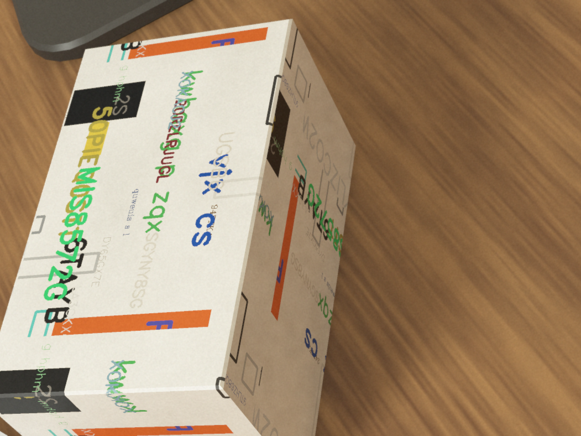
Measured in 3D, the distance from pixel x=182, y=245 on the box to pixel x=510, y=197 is 4.6 inches.
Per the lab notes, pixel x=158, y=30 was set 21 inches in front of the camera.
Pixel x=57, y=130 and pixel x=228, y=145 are 6.1 inches apart.
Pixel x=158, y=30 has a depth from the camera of 21 inches.
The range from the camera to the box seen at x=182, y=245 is 14.5 inches.
